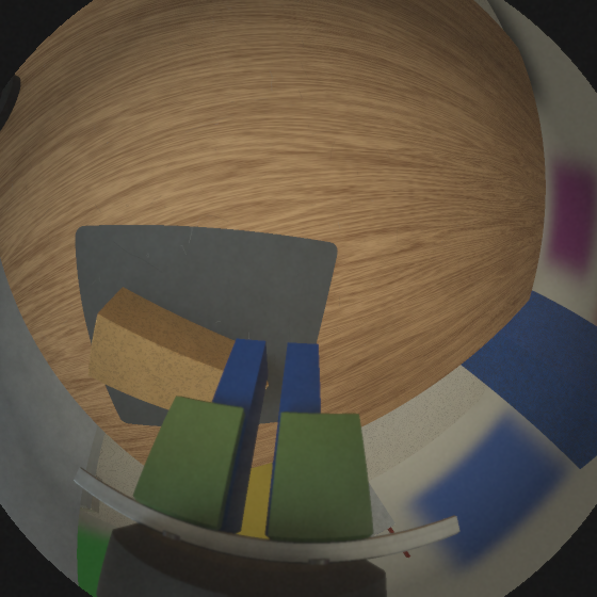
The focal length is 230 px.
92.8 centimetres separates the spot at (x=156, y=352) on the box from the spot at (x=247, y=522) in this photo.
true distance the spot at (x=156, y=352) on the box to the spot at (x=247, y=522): 92.8 centimetres
